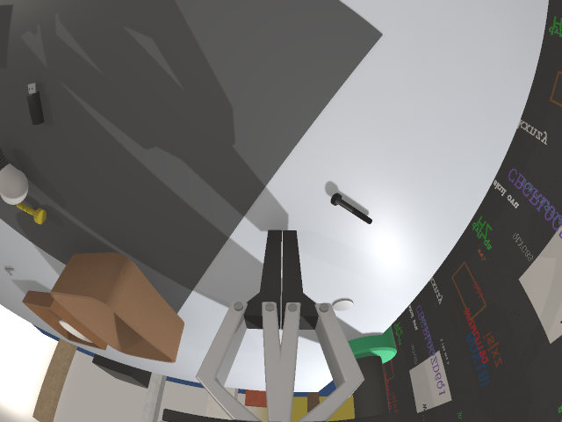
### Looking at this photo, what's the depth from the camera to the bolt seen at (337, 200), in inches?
5.7 inches

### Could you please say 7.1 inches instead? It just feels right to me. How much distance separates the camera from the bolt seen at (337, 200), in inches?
5.7 inches

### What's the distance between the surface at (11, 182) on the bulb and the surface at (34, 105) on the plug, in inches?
3 inches

